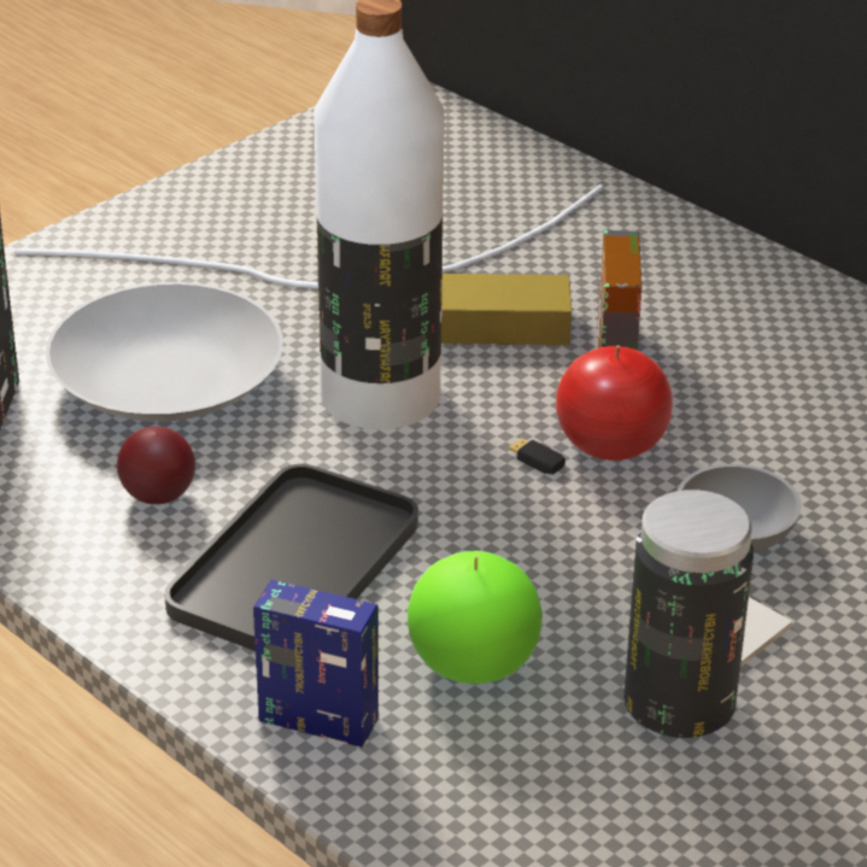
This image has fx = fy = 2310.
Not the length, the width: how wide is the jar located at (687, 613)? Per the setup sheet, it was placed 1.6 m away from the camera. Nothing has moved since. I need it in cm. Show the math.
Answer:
Distance from the camera ~ 160.0 cm (your figure)
Edge pixels: (631, 608), (746, 619)
Span in pixels = sqrt((746 - 631)**2 + (619 - 608)**2) = 116 px
Physical span = distance from the camera * span in pixels / focal length = 160.0 * 116 / 2310 = 8.0 cm
